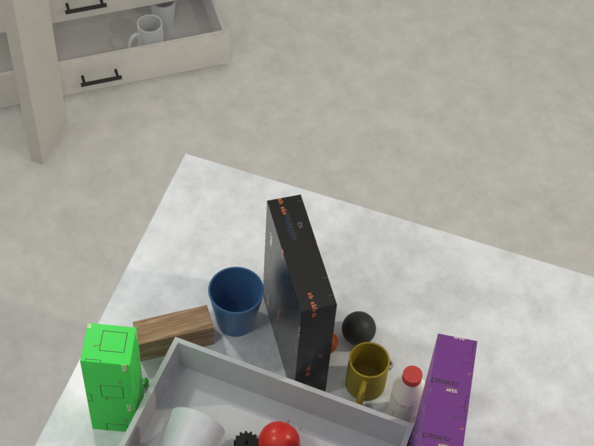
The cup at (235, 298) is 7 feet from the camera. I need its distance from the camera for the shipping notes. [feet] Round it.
7 feet.
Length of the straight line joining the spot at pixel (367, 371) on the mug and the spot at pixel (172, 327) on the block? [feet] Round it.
About 1 foot.
